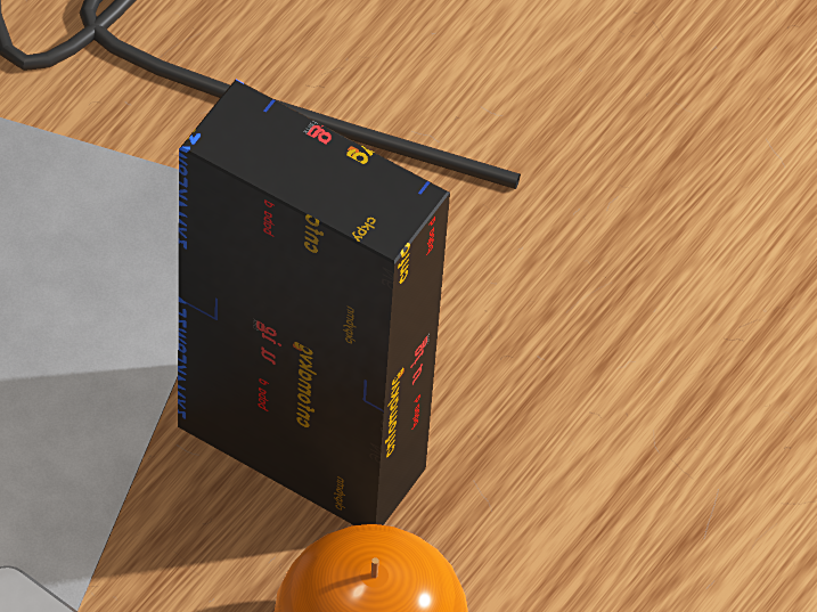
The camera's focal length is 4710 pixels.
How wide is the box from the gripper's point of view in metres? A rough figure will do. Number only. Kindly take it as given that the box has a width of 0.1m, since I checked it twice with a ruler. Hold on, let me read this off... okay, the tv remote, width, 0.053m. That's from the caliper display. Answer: 0.1
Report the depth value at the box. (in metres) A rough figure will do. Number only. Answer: 1.7
